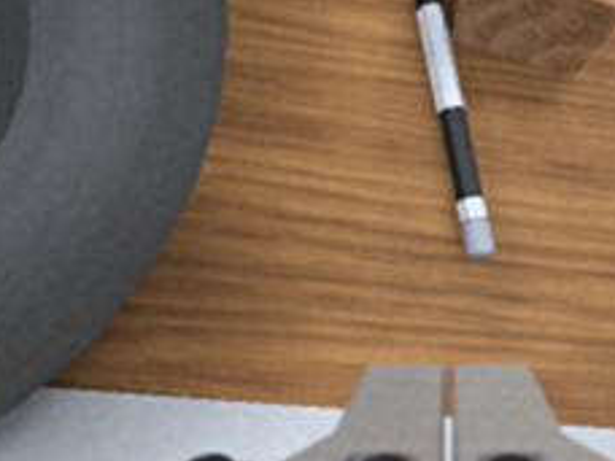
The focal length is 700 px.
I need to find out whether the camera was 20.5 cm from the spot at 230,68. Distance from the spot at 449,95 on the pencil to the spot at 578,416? That's roughly 10.6 cm.
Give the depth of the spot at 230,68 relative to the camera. The spot at 230,68 sits about 22.6 cm away.
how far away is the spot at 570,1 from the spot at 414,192 Roughly 7 cm.
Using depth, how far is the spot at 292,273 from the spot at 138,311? Around 4.3 cm, point to point.
